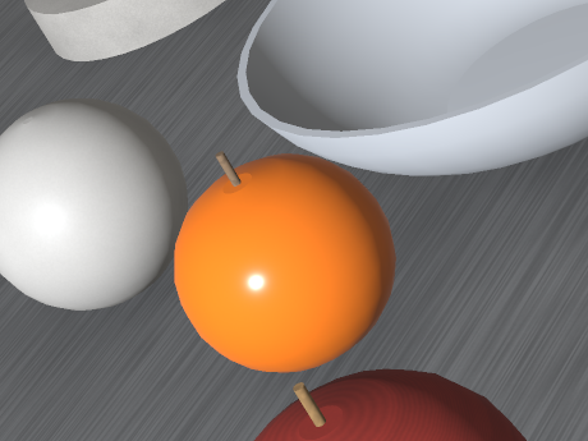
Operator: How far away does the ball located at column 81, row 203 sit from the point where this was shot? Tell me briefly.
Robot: Roughly 0.6 m.
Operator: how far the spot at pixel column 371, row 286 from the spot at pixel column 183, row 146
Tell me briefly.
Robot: Around 0.195 m, point to point.
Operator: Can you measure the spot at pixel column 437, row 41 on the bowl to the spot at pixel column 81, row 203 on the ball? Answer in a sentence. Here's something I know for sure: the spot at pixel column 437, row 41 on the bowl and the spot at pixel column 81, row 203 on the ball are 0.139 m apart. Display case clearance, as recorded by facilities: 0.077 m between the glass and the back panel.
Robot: That's given as 0.139 m.
